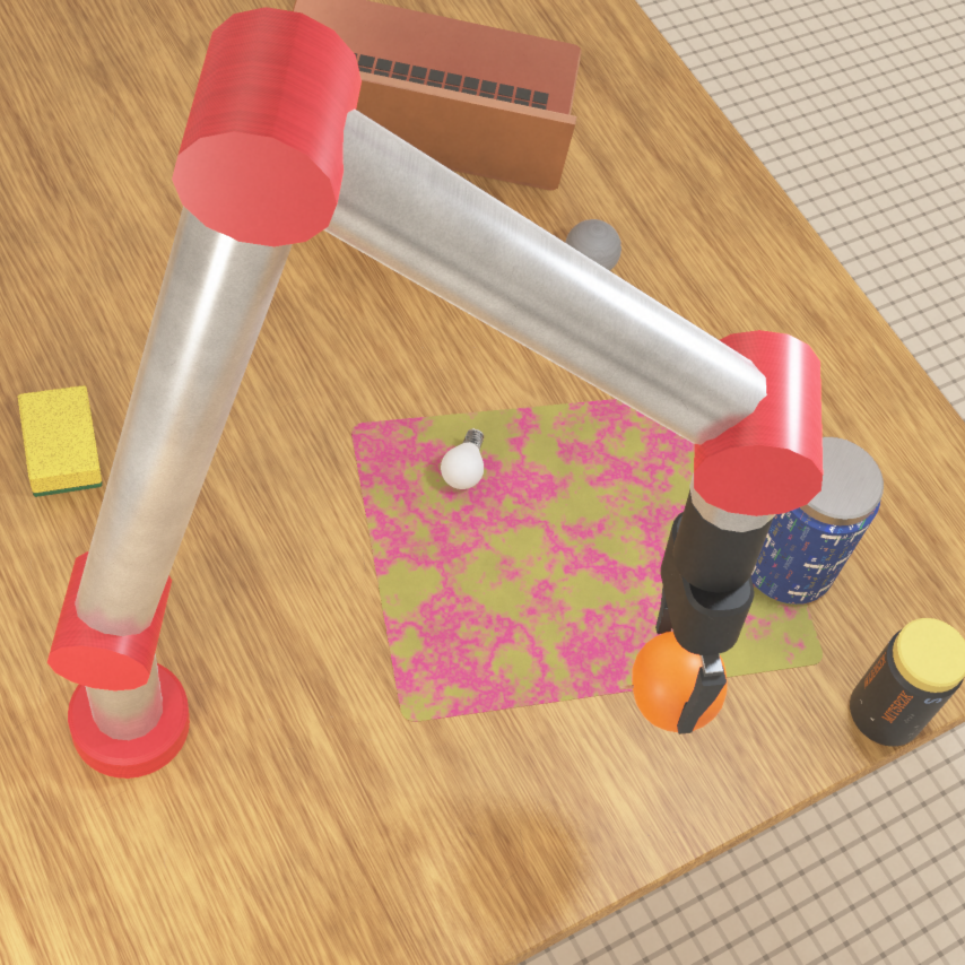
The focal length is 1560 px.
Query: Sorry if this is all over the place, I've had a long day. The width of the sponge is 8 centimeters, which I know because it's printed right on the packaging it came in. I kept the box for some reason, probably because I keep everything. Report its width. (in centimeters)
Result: 8 centimeters
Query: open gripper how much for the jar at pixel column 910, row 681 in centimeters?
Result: 9 centimeters
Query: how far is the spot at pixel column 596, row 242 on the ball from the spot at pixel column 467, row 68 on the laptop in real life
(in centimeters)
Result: 41 centimeters
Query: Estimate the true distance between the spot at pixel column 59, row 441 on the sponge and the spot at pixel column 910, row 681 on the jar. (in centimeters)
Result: 103 centimeters
